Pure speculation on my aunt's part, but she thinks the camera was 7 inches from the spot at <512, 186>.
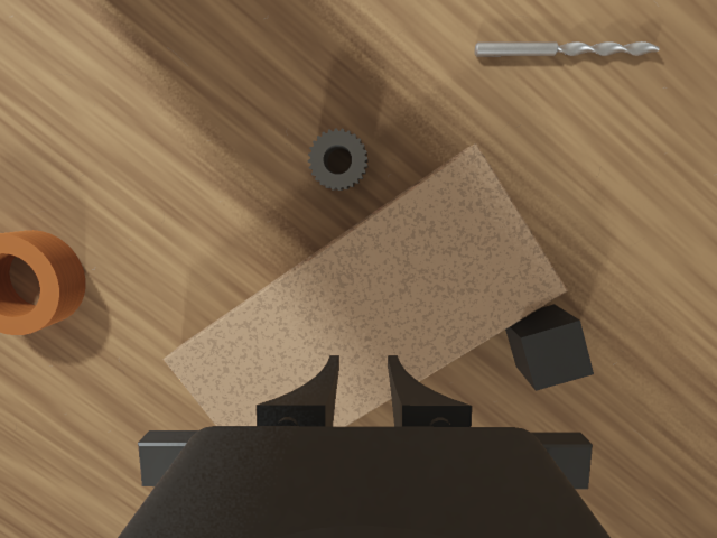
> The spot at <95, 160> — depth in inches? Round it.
Maybe 8 inches.
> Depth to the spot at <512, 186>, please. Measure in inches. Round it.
8 inches or so.
